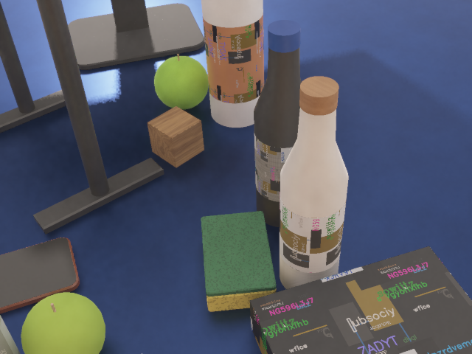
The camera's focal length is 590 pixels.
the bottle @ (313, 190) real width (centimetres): 6
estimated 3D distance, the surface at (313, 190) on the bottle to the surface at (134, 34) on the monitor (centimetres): 61
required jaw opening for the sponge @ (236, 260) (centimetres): 7
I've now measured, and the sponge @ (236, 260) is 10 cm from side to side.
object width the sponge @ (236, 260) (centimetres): 10
